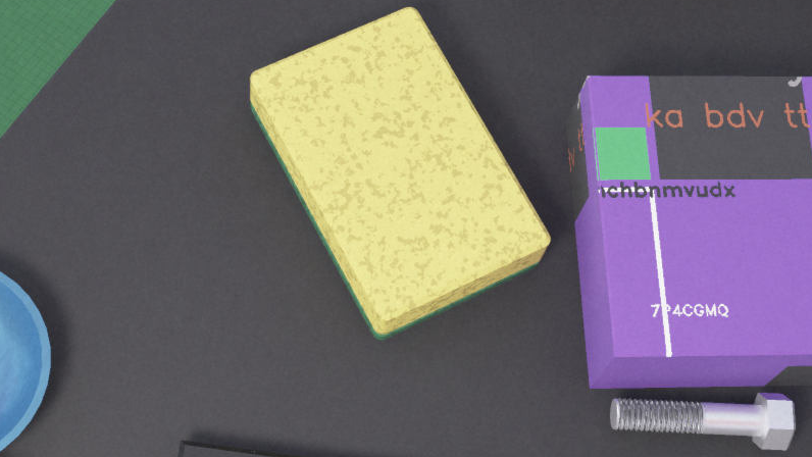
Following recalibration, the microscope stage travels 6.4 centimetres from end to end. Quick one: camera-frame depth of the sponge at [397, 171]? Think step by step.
Actual span ≈ 11.3 cm
Endpoints: (328, 39), (468, 299)
Span in the image = √((468 - 328)² + (299 - 39)²) = 295 px
Focal length ≈ 1470 px
Distance from the camera = focal length × actual span / span in the image = 1470 × 11.3 / 295 = 56.3 cm
